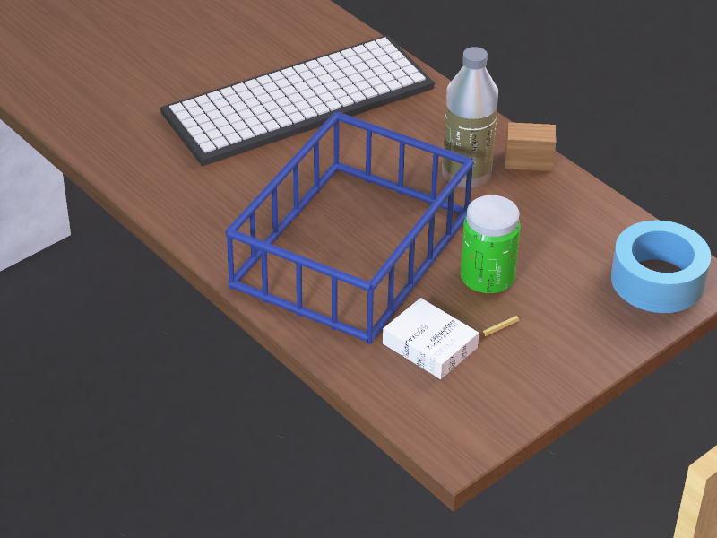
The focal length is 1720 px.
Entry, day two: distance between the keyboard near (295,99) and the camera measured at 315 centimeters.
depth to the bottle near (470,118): 290 centimeters
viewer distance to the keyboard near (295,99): 315 centimeters
